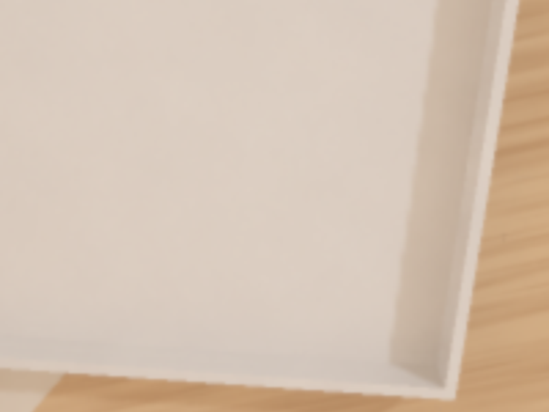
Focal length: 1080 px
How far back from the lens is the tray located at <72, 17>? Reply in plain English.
0.333 m, roughly.
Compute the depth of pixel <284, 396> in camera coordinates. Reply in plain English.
0.386 m from the camera.
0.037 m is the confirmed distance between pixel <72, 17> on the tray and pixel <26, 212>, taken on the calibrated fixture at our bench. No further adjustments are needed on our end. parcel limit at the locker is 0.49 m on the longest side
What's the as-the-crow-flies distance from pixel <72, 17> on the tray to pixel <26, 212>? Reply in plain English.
It comes to 0.037 m.
